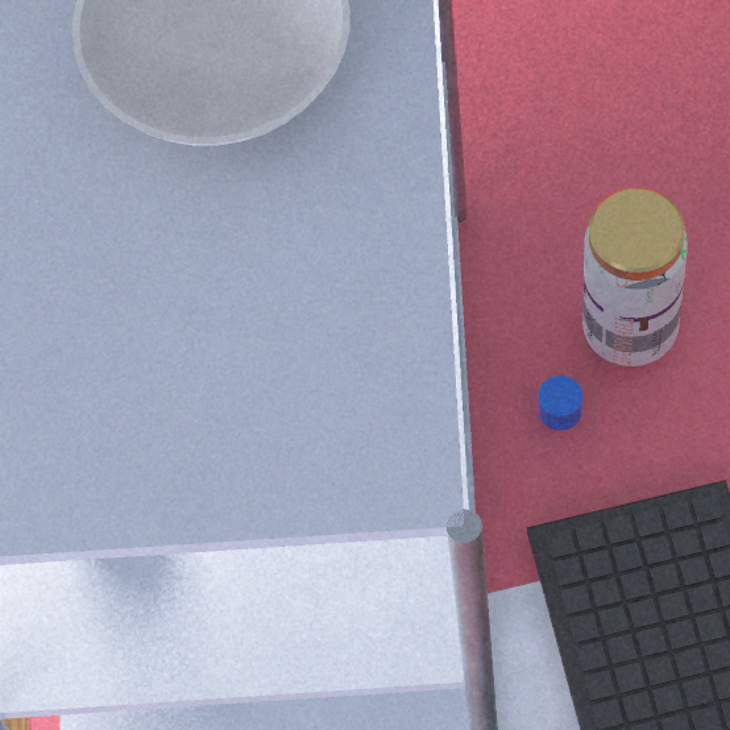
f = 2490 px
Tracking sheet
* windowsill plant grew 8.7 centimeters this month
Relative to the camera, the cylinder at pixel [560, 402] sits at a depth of 159 centimeters.
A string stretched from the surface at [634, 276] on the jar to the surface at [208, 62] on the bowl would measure 53 centimeters.
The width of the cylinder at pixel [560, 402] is 3 centimeters.
